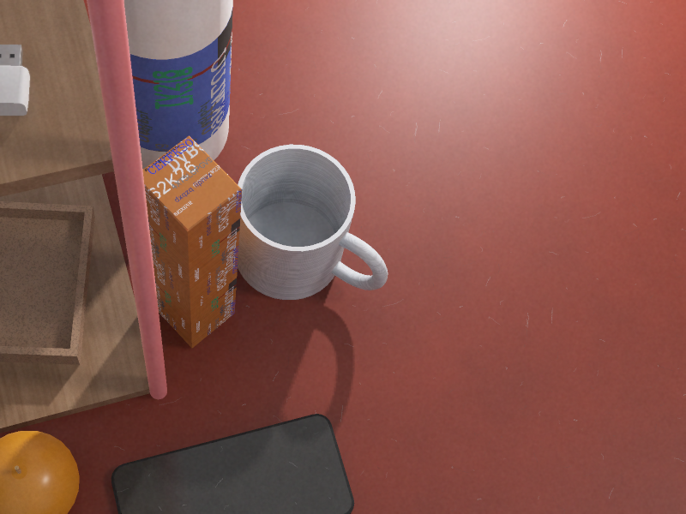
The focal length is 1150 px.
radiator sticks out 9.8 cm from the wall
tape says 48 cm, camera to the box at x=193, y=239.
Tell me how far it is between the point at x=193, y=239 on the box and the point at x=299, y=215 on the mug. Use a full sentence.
The point at x=193, y=239 on the box and the point at x=299, y=215 on the mug are 16.3 cm apart.

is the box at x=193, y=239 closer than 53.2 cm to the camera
Yep.

